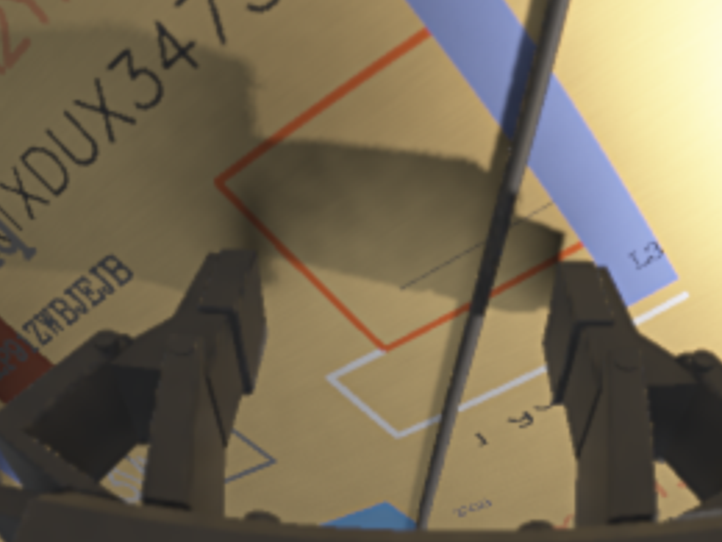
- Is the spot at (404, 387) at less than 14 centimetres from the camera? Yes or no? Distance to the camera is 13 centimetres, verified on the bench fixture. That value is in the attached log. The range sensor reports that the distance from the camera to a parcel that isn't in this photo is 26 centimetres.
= Yes.
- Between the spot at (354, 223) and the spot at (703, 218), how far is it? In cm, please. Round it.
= 6
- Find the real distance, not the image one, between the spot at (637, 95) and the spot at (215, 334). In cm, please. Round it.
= 7
